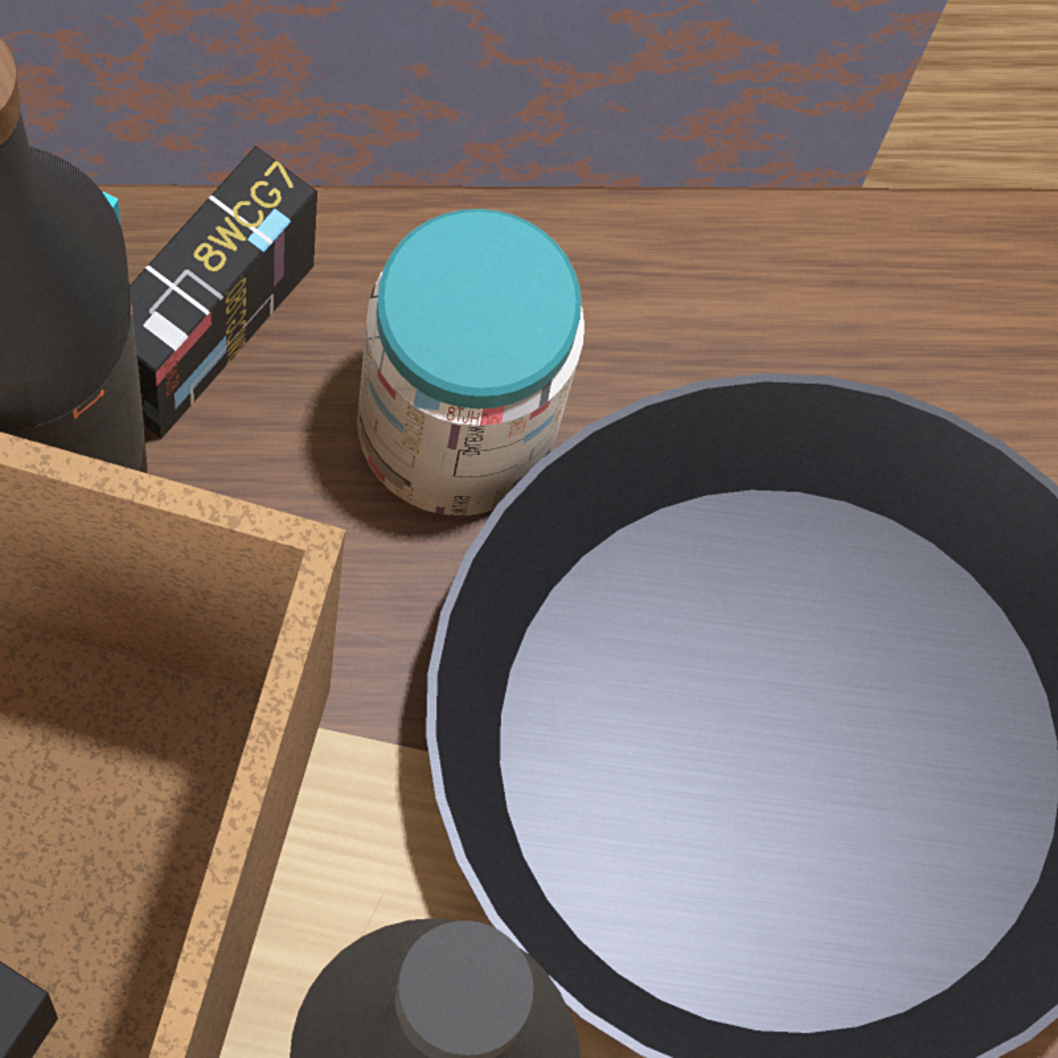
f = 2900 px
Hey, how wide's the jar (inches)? 2.6
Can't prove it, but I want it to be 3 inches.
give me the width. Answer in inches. 2.6
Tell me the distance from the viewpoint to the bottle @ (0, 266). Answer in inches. 31
